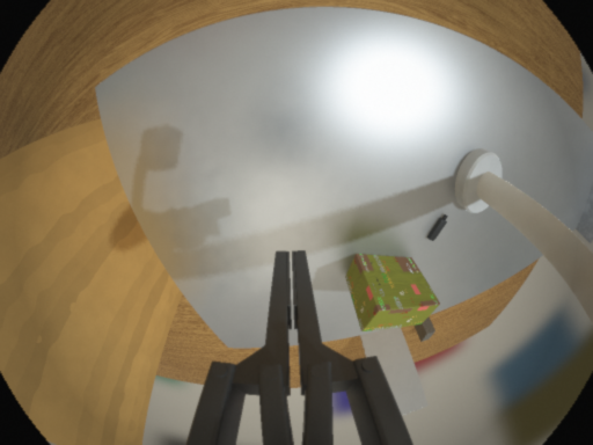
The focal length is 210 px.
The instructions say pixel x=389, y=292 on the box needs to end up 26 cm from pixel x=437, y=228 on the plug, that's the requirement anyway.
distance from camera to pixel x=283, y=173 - 19.4 cm
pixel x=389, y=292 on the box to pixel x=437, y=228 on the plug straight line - 11.6 cm
